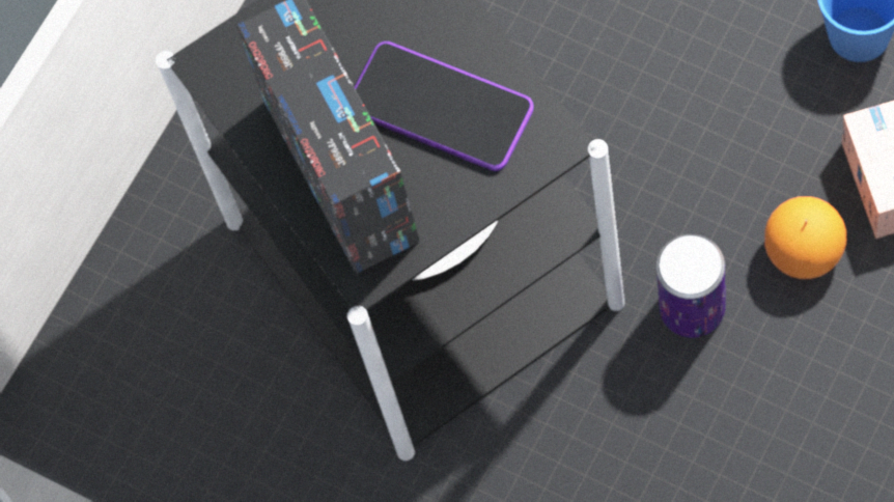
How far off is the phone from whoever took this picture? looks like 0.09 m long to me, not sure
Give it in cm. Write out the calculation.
Actual span: about 15.3 cm
Edges: (362, 74), (519, 137)
Span in the image = sqrt((519 - 362)^2 + (137 - 74)^2) = 169 px
Focal length: about 3000 px
Distance = focal length * actual span / span in the image = 3000 * 15.3 / 169 = 271.6 cm
